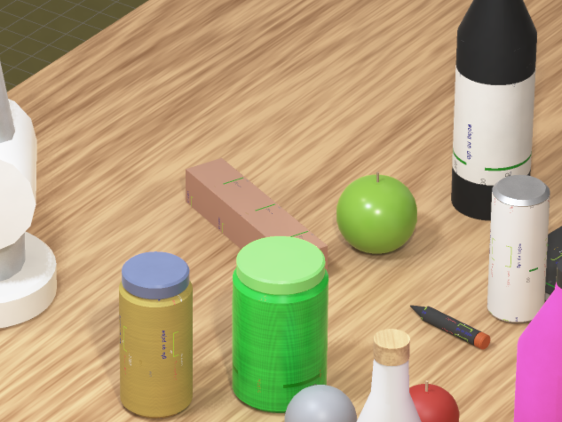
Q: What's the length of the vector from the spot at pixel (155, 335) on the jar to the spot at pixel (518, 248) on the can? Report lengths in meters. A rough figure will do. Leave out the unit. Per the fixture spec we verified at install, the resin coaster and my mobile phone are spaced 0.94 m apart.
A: 0.4
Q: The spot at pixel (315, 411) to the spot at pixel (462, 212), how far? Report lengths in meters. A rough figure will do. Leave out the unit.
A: 0.5
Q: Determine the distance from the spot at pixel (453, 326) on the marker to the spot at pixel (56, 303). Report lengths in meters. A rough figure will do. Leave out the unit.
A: 0.4
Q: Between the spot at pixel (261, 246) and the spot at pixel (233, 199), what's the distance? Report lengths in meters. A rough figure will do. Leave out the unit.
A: 0.3
